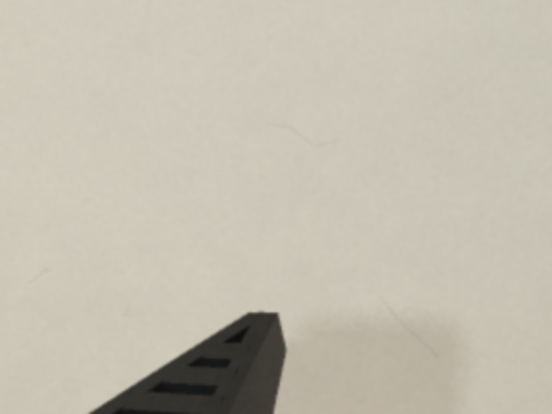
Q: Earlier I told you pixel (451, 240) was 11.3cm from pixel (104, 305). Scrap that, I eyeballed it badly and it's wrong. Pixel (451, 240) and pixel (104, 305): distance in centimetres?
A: 8.5
